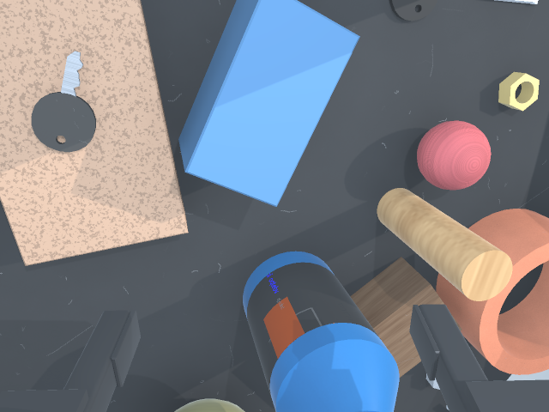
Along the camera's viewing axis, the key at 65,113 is 0.201 m out.
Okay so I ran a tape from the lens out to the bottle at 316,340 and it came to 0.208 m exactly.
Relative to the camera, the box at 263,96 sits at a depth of 0.185 m.
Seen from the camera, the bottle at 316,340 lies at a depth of 0.208 m.
